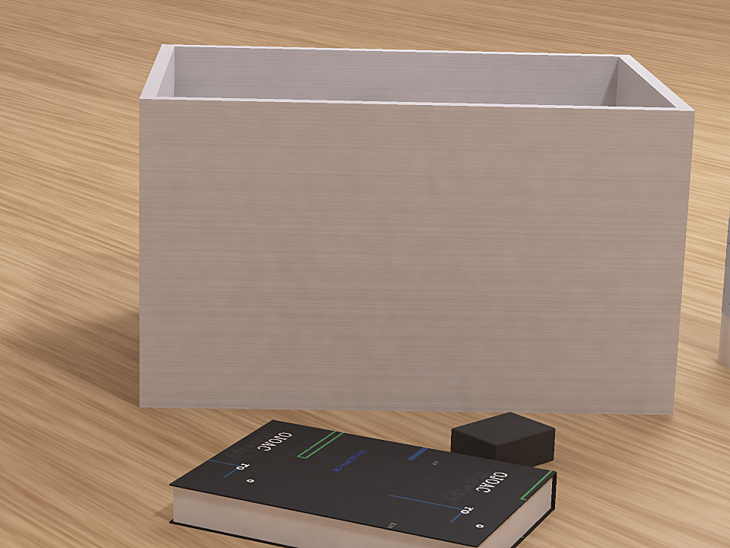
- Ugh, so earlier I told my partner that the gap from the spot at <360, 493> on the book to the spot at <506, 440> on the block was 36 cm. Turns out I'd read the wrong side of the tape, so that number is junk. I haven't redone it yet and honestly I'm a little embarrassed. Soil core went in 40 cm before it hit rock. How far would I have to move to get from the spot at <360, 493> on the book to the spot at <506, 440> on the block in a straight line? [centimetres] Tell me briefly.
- approx 14 cm
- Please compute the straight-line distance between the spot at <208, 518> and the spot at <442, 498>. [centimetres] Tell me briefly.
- Estimated: 14 cm.
